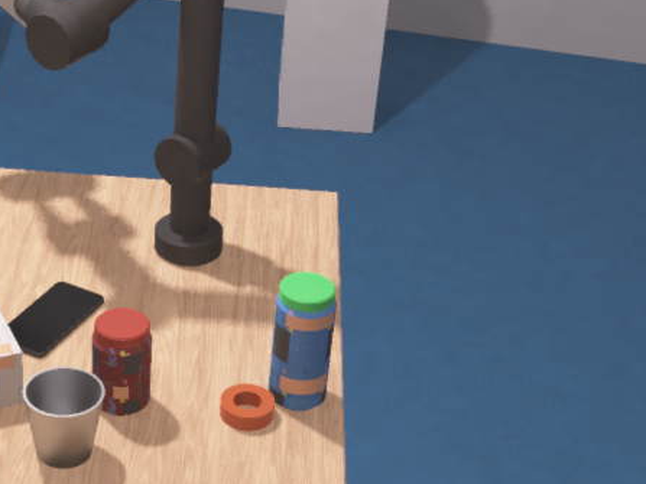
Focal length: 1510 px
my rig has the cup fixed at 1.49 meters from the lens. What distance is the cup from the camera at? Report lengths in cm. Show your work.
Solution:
Distance from the camera: about 149.0 cm (your figure)
So the depth is 149.0 cm.
